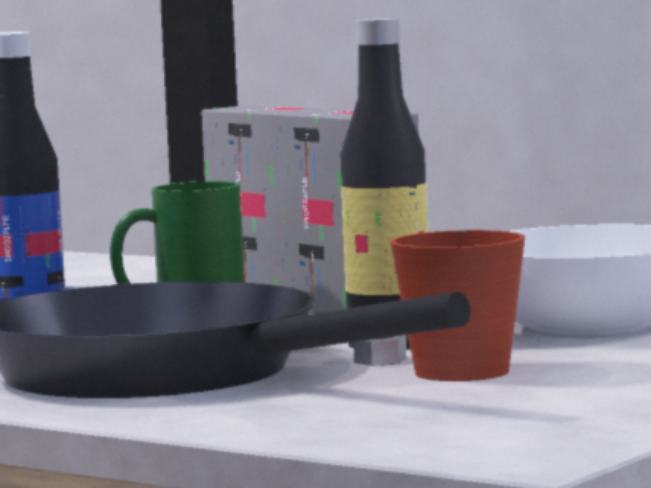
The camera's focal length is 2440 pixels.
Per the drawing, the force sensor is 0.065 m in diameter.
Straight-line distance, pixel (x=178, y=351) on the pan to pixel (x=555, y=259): 0.29 m.
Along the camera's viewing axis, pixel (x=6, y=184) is 1.76 m out.
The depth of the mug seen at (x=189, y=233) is 1.83 m.
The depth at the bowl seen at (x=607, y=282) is 1.69 m.
